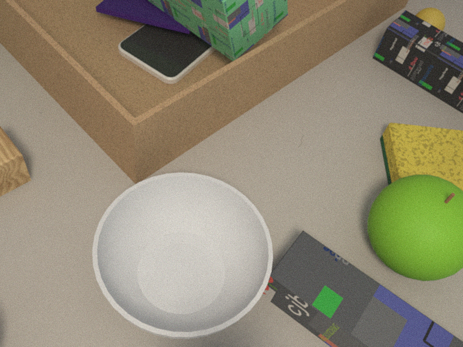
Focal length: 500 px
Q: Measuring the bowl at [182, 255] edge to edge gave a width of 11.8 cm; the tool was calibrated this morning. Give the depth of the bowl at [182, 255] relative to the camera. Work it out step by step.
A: True span ≈ 11.8 cm (from the question)
Endpoints: (121, 194), (243, 316)
Span in pixels = √((243 - 121)² + (316 - 194)²) = 173 px
Depth = focal length × true span / span in pixels = 500 × 11.8 / 173 = 34.1 cm
